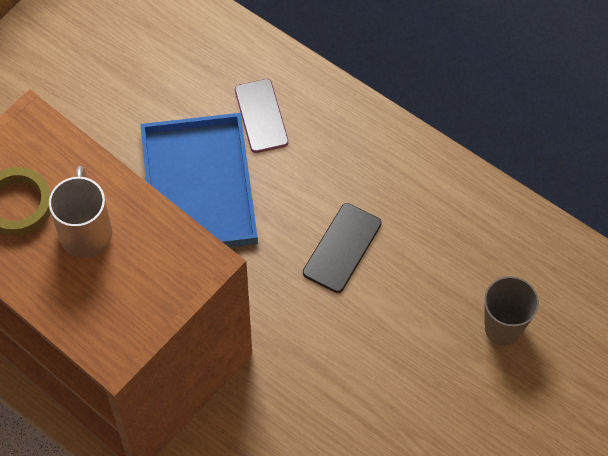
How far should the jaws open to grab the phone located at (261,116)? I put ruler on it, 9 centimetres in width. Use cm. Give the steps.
True size ≈ 9.0 cm, as given
So the width is 9.0 cm.
